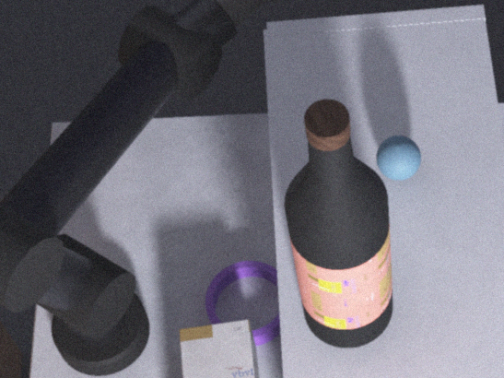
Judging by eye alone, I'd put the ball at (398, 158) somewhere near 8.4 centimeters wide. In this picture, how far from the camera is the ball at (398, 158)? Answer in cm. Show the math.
True size ≈ 3.9 cm
Endpoints: (376, 158), (420, 158)
Apparent size = 420 − 376 = 44 px
Focal length ≈ 1370 px
Depth = focal length × true size / apparent size = 1370 × 3.9 / 44 = 121.4 cm
